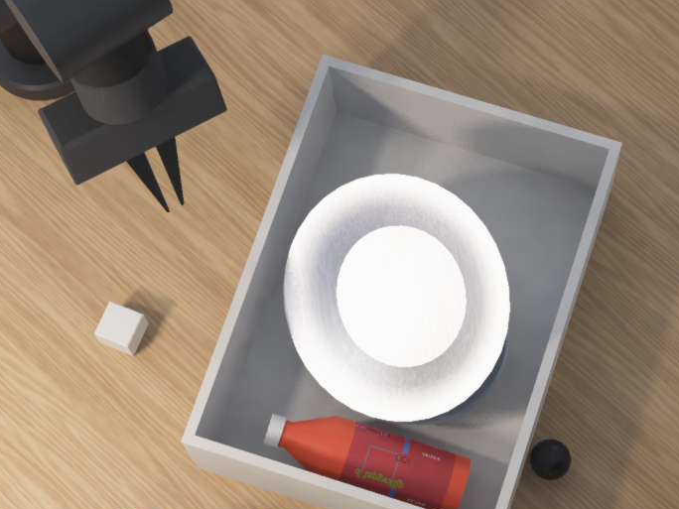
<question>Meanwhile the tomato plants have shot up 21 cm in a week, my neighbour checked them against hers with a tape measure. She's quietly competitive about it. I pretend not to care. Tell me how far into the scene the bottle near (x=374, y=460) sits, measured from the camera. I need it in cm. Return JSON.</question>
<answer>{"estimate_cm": 178}</answer>
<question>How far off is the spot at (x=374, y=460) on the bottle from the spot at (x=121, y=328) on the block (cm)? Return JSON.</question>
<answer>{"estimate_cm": 29}</answer>
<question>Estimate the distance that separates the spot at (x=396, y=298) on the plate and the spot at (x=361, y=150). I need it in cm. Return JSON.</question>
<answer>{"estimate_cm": 22}</answer>
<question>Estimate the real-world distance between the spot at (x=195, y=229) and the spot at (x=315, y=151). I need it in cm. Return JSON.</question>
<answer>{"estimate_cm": 15}</answer>
